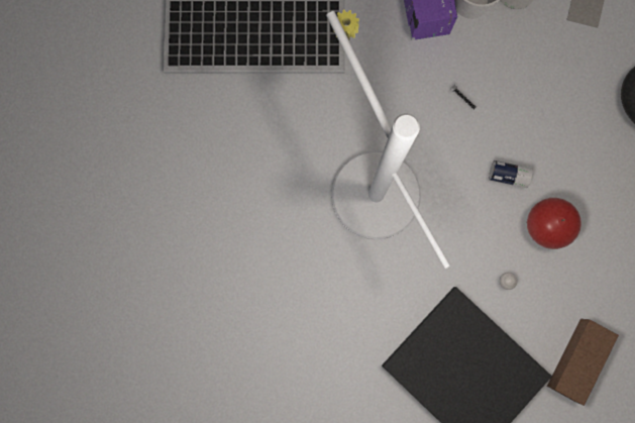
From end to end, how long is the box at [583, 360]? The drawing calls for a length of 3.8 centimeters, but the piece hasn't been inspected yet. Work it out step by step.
Depth ≈ 101.6 cm
Edges: (565, 396), (600, 325)
Span in the image = √((600 − 565)² + (396 − 325)²) = 79 px
Focal length ≈ 670 px
True span = depth × span in the image / focal length = 101.6 × 79 / 670 = 12.0 cm
